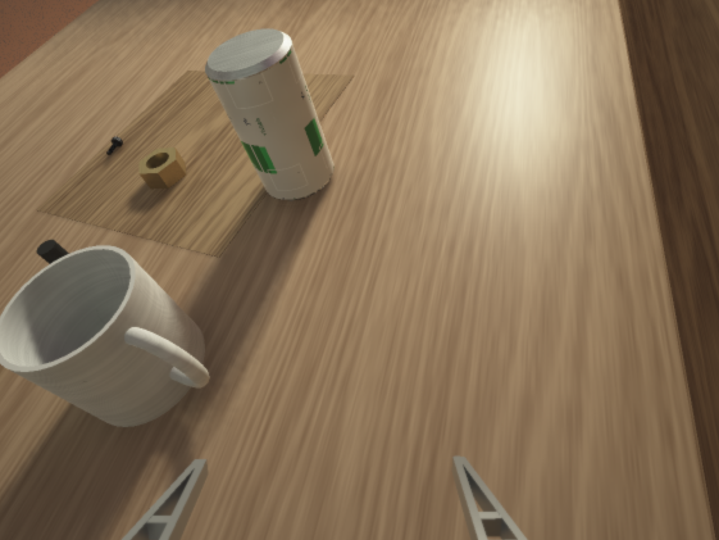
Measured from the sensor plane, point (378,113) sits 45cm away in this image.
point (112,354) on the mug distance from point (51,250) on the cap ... 20.1cm
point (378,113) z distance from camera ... 45cm
